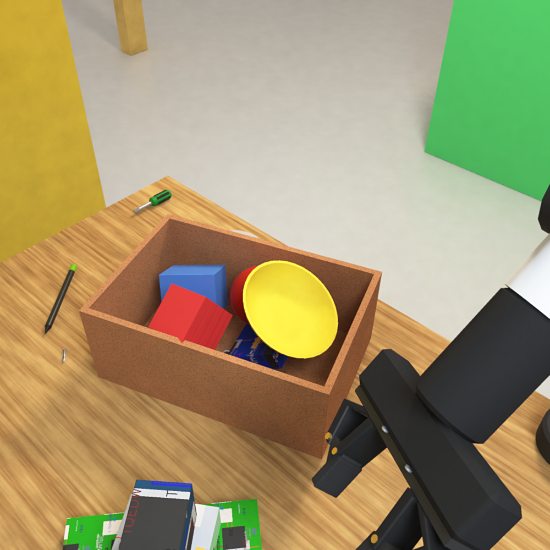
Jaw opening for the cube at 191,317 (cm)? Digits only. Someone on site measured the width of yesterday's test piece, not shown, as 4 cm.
5
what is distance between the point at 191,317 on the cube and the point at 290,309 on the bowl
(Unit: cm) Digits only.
12
